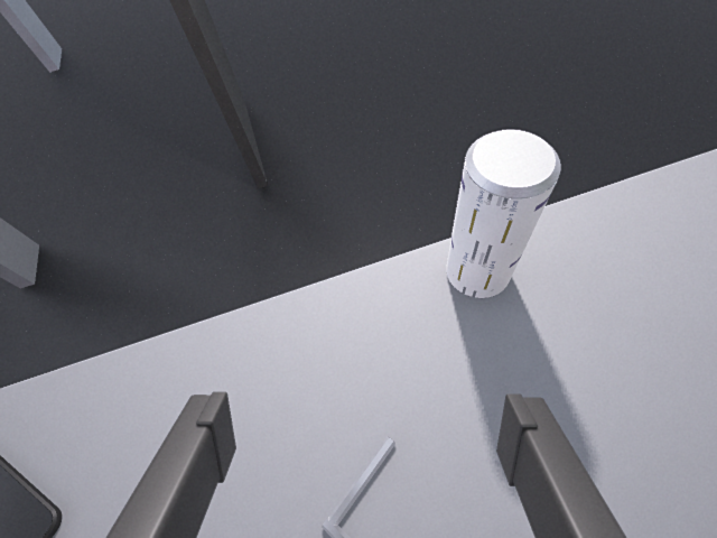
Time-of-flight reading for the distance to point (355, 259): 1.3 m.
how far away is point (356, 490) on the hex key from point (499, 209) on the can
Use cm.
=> 19.7 centimeters.
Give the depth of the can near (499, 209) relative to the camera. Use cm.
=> 22.4 centimeters.
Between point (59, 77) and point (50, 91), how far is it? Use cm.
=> 10.6 centimeters.
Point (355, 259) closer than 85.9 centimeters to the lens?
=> Nope.
